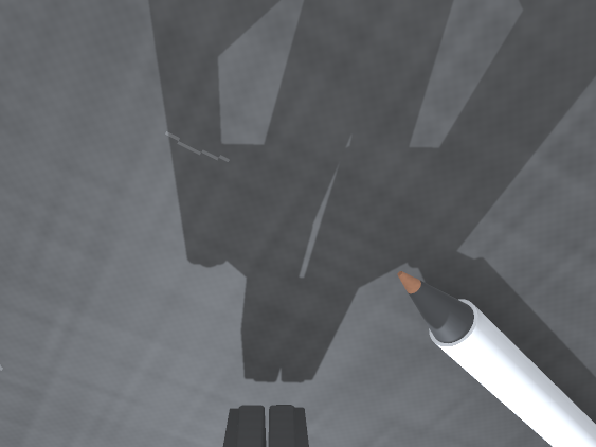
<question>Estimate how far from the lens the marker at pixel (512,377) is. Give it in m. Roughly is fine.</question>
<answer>0.11 metres</answer>
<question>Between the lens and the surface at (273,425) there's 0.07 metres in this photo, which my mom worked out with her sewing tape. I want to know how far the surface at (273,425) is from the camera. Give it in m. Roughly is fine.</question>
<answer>0.07 metres</answer>
